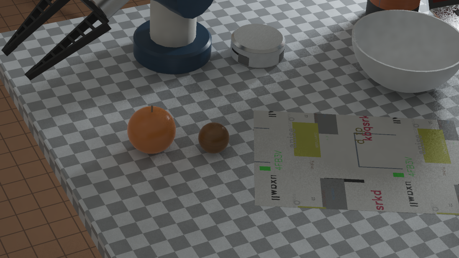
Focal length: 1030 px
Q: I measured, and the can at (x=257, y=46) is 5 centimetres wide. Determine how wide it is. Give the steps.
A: True size = 5.0 cm, as given
Answer: 5.0 cm
